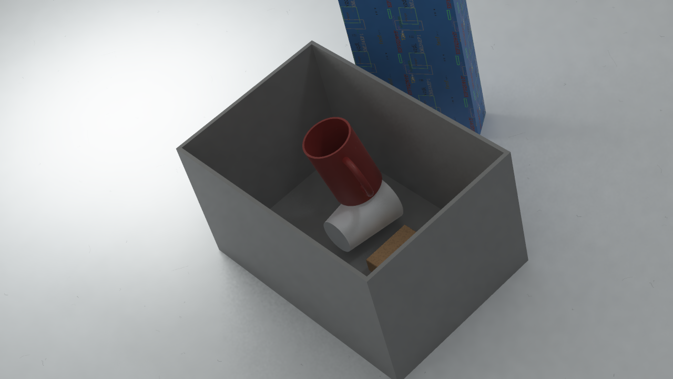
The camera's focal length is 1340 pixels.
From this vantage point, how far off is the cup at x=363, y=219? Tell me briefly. Looks like 1.88 m.
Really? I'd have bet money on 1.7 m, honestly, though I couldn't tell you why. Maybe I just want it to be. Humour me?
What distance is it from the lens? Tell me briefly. Maybe 1.88 m.
